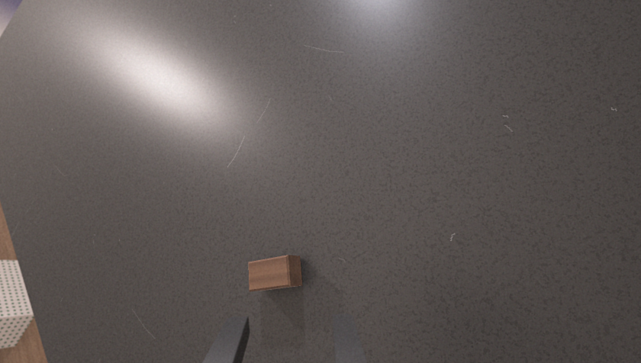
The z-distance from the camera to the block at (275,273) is 8.5 in.
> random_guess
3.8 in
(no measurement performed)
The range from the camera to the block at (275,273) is 8.5 in.
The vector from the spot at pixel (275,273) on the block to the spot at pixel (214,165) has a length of 5.5 in.
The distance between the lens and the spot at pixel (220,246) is 10.7 in.
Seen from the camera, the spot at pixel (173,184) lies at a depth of 12.7 in.
